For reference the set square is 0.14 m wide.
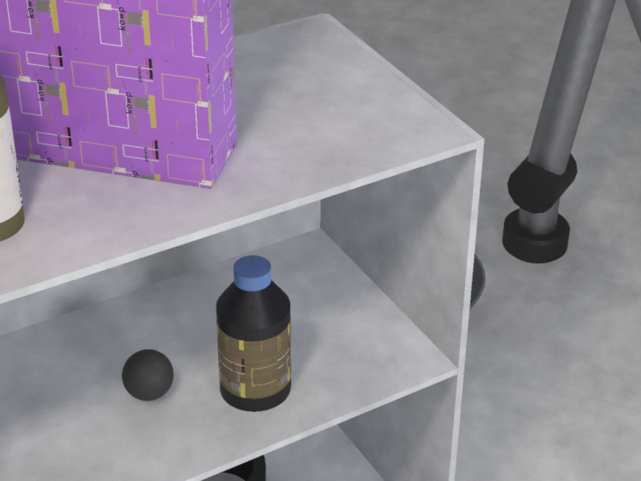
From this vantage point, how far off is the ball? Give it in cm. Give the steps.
Real size ≈ 4.2 cm
Endpoints: (122, 375), (173, 375)
Size in the image = 173 − 122 = 51 px
Focal length ≈ 1380 px
Depth = focal length × real size / size in the image = 1380 × 4.2 / 51 = 113.6 cm
